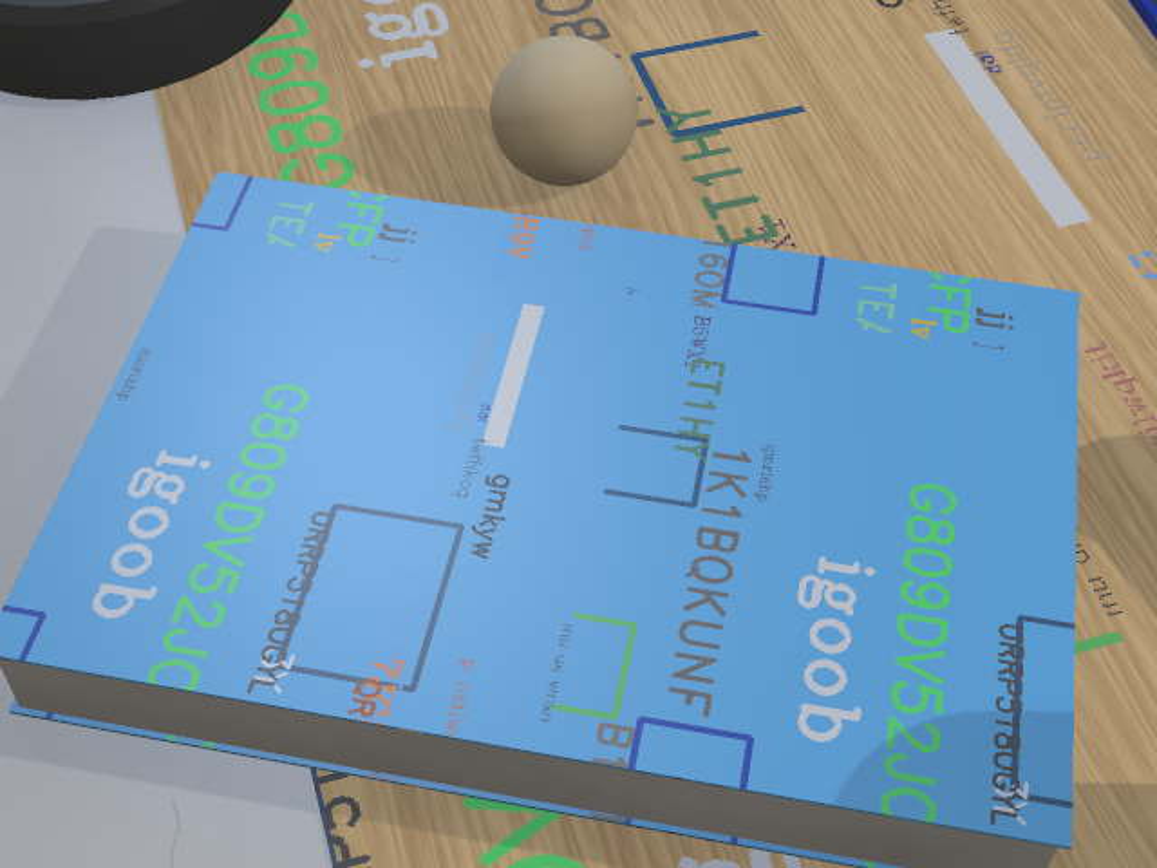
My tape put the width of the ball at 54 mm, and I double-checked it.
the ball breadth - 54 mm
